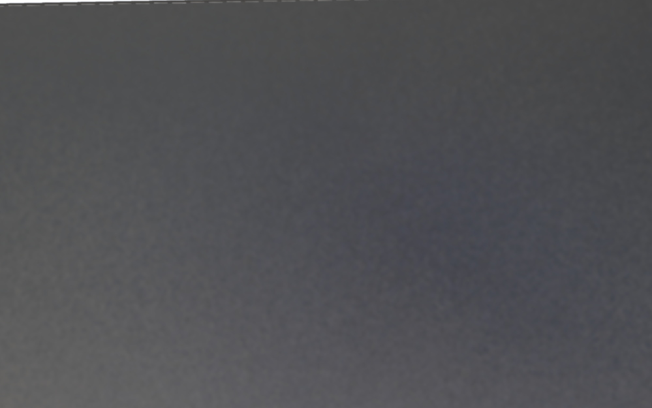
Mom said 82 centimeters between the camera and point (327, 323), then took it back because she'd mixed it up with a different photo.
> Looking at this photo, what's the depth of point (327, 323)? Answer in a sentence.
Point (327, 323) is at a depth of 15.3 centimeters.
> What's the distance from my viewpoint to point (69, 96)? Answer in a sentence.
Seen from the camera, point (69, 96) lies at a depth of 14.6 centimeters.
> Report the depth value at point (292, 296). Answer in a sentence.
Point (292, 296) is at a depth of 15.3 centimeters.
